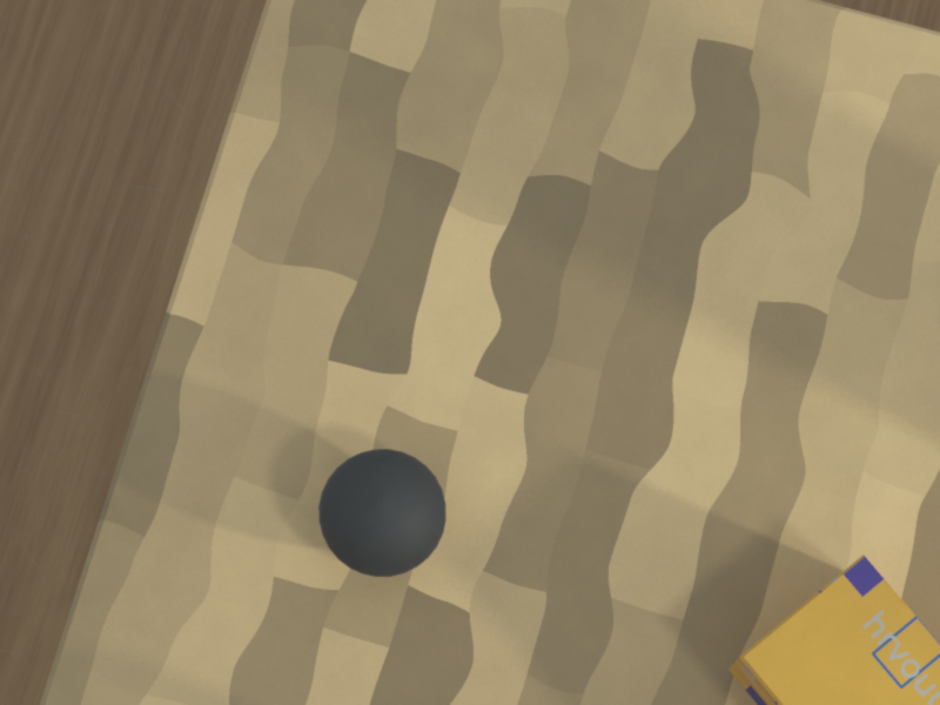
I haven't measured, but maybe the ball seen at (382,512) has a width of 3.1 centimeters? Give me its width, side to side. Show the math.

Distance ≈ 79.5 cm
Endpoints: (319, 512), (445, 512)
Size in the image = 445 − 319 = 126 px
Focal length ≈ 2580 px
True size = distance × size in the image ÷ focal length = 79.5 × 126 ÷ 2580 = 3.9 cm
